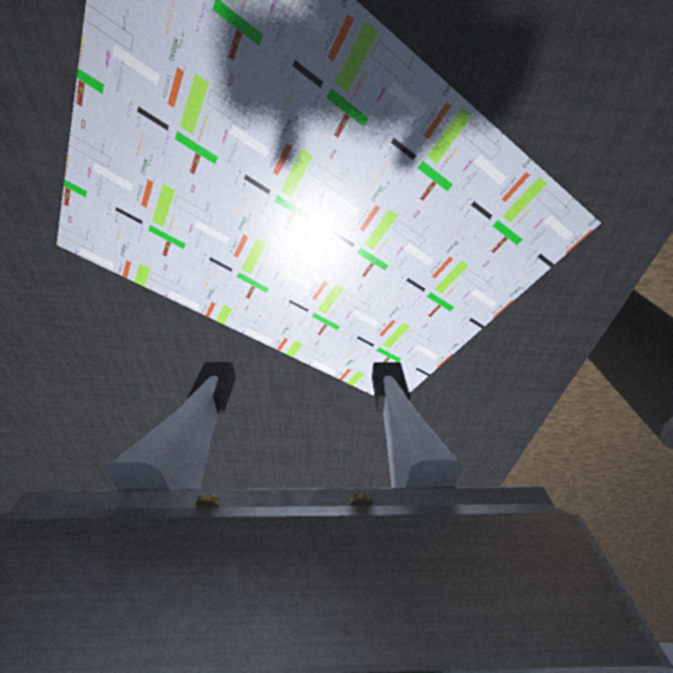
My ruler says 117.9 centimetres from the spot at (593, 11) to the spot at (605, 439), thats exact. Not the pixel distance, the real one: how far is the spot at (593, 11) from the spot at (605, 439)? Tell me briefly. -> Between the spot at (593, 11) and the spot at (605, 439), the distance is 117.9 centimetres.
